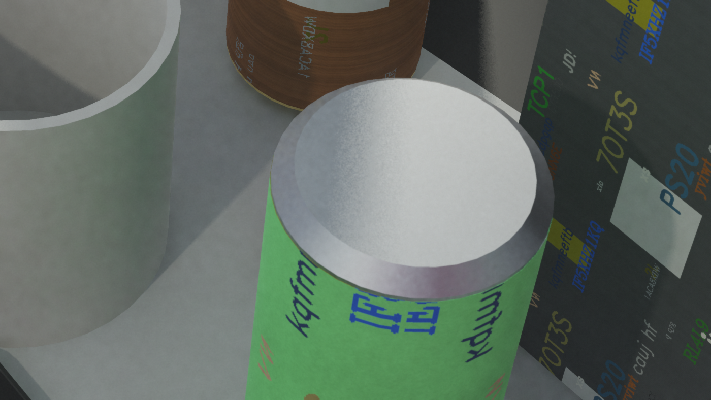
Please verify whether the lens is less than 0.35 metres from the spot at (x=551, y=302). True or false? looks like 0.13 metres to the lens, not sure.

False

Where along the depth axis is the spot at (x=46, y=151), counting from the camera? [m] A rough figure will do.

0.49 metres

